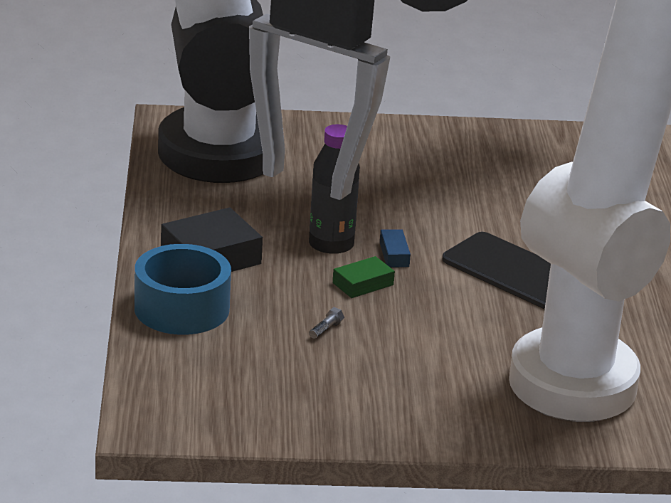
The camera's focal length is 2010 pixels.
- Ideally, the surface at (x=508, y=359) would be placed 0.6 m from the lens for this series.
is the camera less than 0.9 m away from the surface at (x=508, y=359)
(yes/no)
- No
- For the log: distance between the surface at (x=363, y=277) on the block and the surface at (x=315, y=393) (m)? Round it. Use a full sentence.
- Between the surface at (x=363, y=277) on the block and the surface at (x=315, y=393), the distance is 0.2 m.
